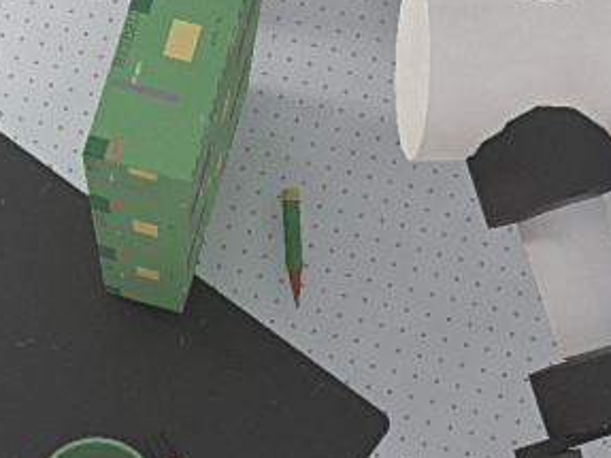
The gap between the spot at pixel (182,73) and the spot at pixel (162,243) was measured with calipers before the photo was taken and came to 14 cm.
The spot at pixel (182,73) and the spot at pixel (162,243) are 14 cm apart.
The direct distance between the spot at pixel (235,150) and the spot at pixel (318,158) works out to 6.4 cm.
